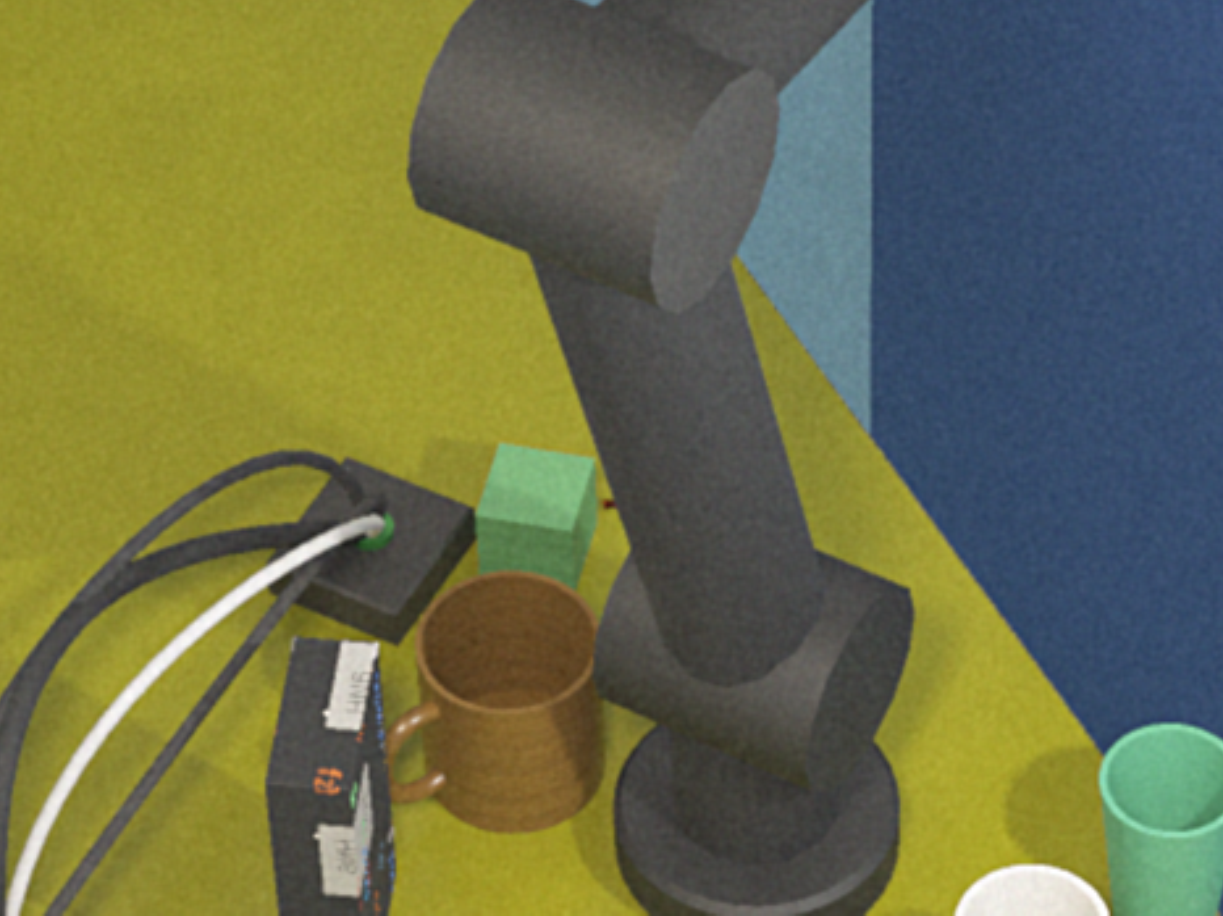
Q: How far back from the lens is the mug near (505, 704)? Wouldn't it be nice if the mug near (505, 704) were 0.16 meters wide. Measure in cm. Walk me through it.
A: Actual span ≈ 8.5 cm
Edges: (421, 702), (602, 702)
Span in the image = 602 - 421 = 181 px
Focal length ≈ 6420 px
Distance = focal length · actual span / span in the image = 6420 · 8.5 / 181 = 301.5 cm
